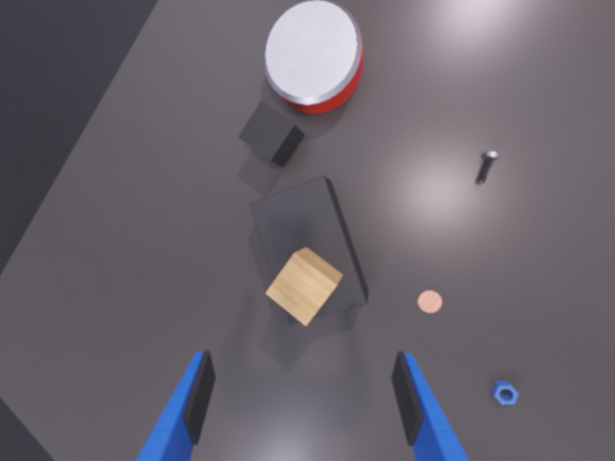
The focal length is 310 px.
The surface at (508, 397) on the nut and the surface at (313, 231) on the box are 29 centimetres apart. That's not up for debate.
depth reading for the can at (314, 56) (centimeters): 34
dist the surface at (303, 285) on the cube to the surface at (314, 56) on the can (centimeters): 25
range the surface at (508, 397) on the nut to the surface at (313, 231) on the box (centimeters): 29
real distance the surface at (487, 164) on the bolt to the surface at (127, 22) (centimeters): 183
